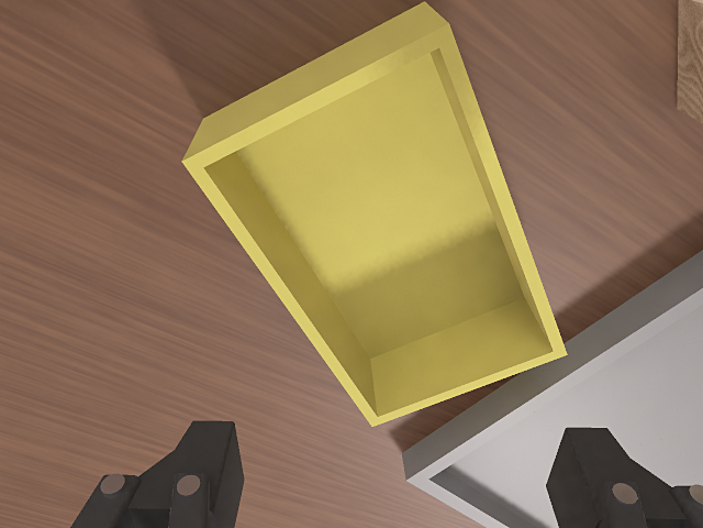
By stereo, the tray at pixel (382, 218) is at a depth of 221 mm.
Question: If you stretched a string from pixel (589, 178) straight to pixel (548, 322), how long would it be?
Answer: Around 62 mm.

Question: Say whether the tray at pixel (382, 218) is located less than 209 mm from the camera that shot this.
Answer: No.

